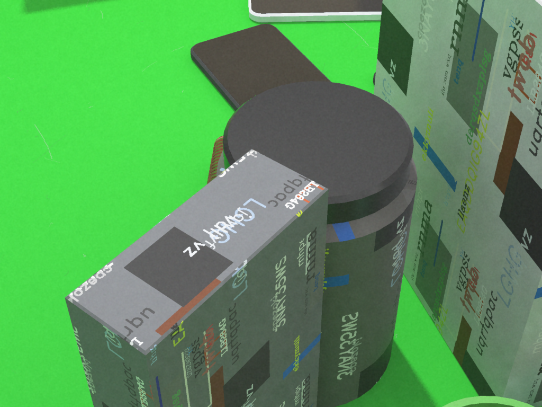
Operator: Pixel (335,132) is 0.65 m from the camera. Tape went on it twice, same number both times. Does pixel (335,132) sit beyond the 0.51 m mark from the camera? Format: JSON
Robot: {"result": true}
